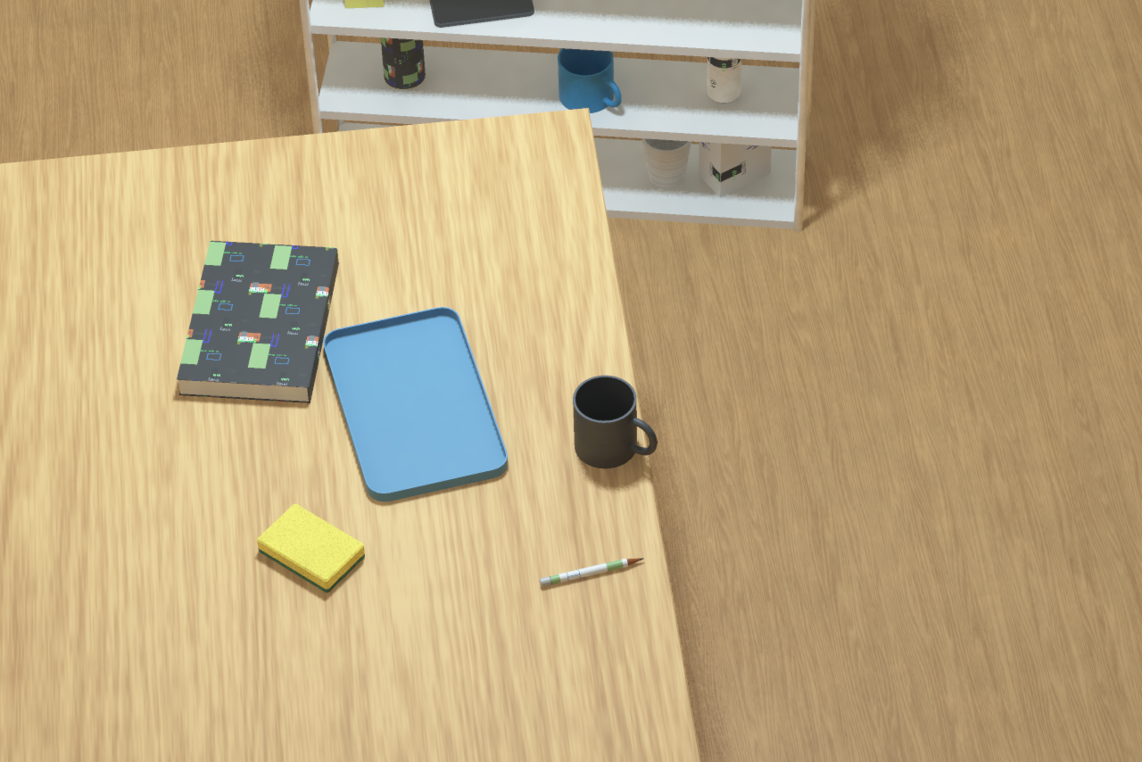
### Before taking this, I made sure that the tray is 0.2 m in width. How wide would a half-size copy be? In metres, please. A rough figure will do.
0.1 m

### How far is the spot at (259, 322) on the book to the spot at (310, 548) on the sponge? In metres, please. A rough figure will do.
0.4 m

